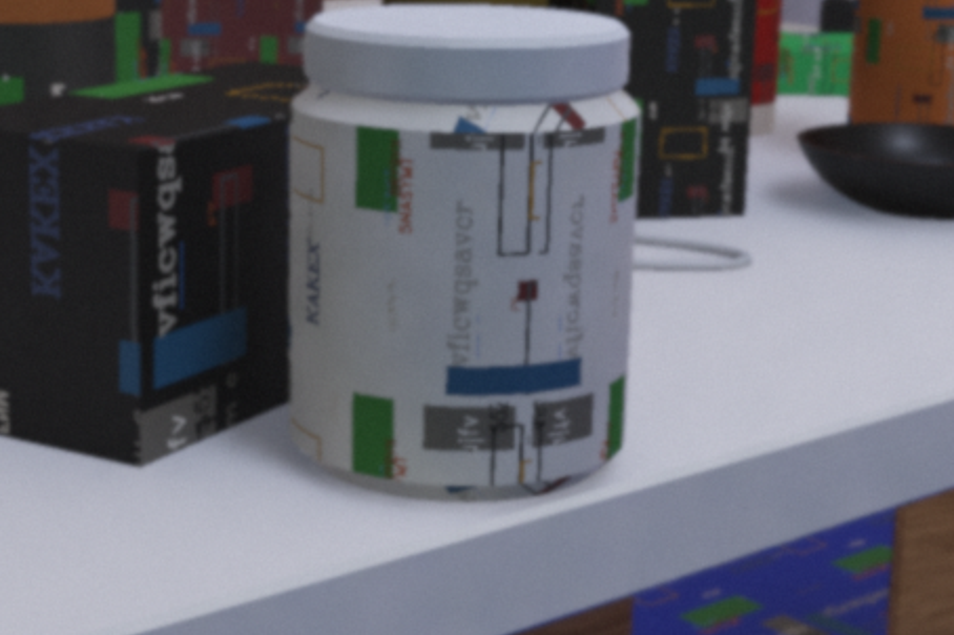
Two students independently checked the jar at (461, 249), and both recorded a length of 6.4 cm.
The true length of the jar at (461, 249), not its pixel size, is 6.4 cm.
